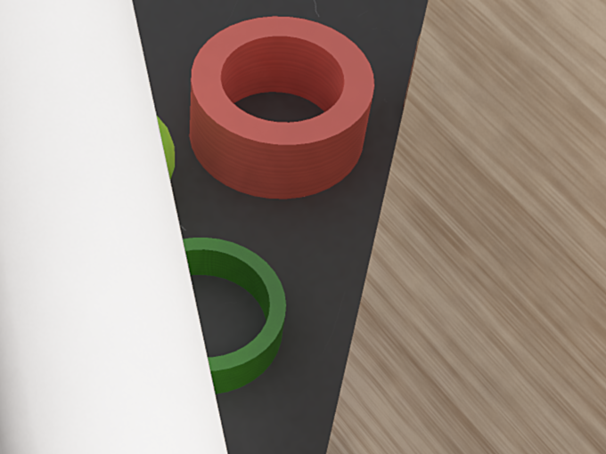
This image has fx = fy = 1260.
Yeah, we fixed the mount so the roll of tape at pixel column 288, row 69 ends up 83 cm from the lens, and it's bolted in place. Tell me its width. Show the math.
Depth = 83.0 cm (your figure)
Edges: (191, 104), (369, 110)
Size in the image = √((369 - 191)² + (110 - 104)²) = 178 px
True size = depth · size in the image / focal length = 83.0 · 178 / 1260 = 11.7 cm
